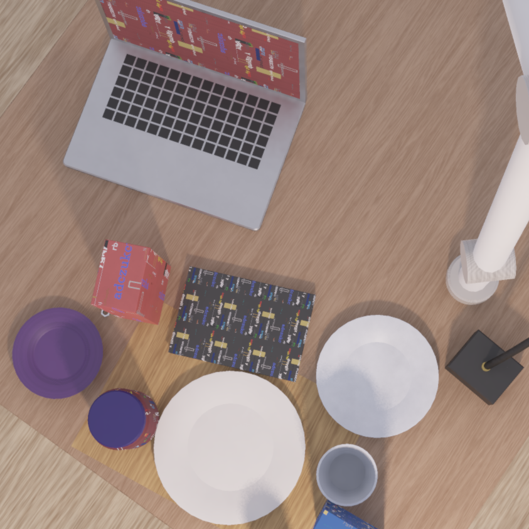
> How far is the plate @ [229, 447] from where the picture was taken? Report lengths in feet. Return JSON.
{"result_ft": 5.1}
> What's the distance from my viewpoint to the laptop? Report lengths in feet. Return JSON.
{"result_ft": 5.3}
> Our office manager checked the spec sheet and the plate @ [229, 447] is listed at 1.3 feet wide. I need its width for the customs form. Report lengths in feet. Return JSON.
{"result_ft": 1.3}
